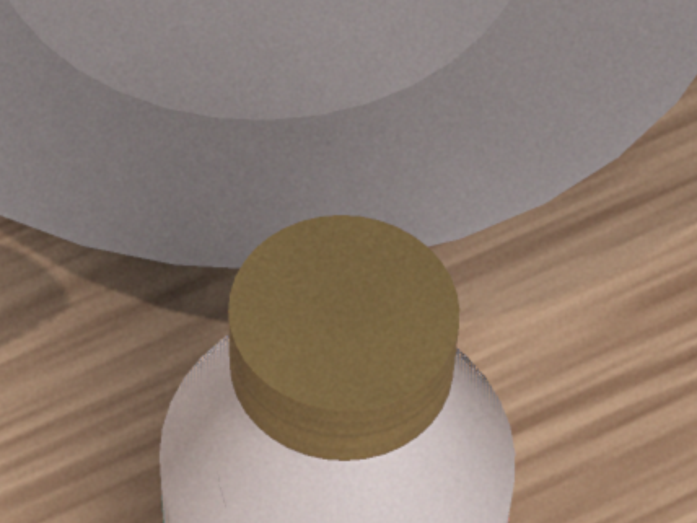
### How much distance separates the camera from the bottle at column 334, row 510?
In camera coordinates, the bottle at column 334, row 510 has a depth of 0.339 metres.

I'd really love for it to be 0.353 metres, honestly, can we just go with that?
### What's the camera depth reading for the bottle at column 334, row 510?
In camera coordinates, the bottle at column 334, row 510 has a depth of 0.339 metres.

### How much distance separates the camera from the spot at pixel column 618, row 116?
The spot at pixel column 618, row 116 has a depth from the camera of 0.484 metres.

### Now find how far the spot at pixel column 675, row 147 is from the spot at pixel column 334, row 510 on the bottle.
The distance from the spot at pixel column 334, row 510 on the bottle to the spot at pixel column 675, row 147 is 0.183 metres.

